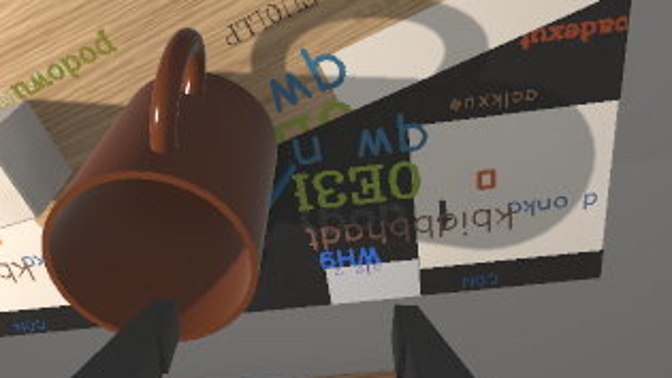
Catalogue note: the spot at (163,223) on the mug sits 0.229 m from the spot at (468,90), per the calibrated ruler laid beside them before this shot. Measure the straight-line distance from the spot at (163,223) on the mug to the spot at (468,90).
0.229 m

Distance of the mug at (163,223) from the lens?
About 0.418 m

